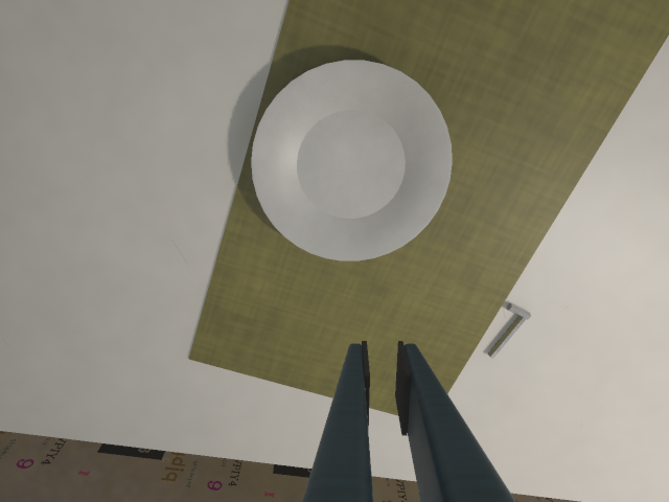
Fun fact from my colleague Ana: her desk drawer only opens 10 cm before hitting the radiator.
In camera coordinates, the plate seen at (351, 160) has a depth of 32.7 cm.
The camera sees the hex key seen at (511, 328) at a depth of 39.6 cm.
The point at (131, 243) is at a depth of 35.7 cm.
